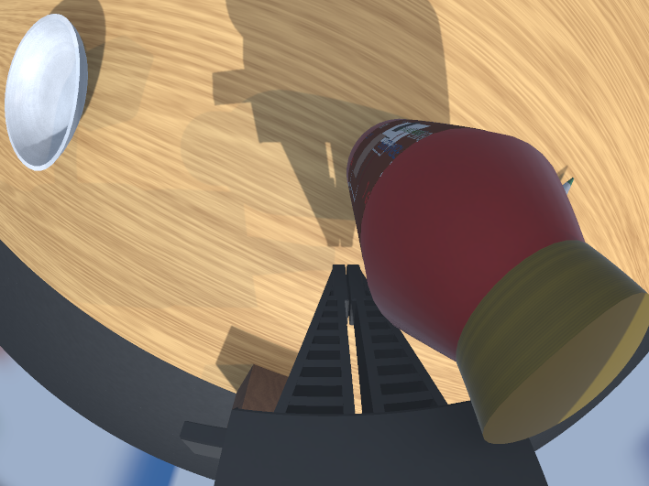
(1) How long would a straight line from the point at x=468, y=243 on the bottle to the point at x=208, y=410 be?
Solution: 2.145 m.
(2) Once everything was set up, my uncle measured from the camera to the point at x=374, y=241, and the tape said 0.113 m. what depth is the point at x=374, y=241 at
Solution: 0.113 m.
